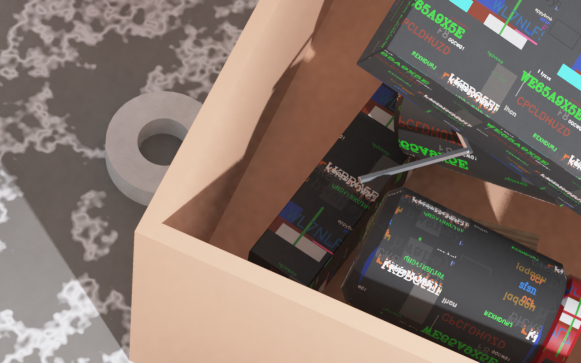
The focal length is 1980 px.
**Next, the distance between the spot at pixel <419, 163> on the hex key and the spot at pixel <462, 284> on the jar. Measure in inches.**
3.1

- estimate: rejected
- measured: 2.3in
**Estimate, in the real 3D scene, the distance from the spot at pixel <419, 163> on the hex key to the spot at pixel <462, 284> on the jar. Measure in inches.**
2.3

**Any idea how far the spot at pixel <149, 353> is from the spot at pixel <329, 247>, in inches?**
3.4

